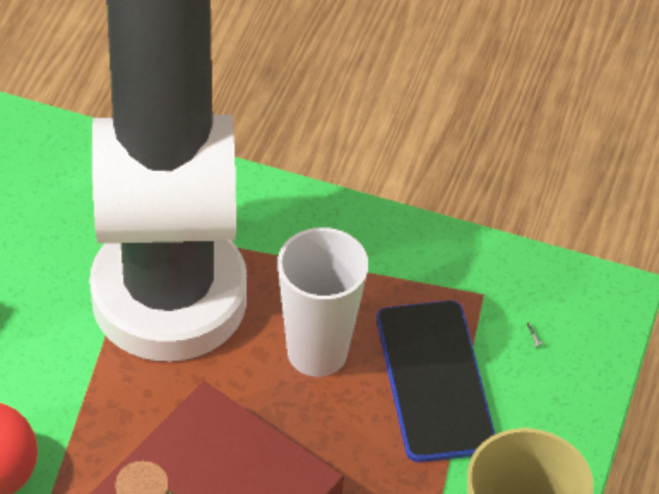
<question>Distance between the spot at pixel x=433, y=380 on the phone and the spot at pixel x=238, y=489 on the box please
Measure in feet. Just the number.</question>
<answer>0.7</answer>
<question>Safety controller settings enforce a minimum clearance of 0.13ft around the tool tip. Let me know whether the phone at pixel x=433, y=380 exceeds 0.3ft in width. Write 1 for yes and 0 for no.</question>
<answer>0</answer>
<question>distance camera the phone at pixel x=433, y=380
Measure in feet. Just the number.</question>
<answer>5.1</answer>
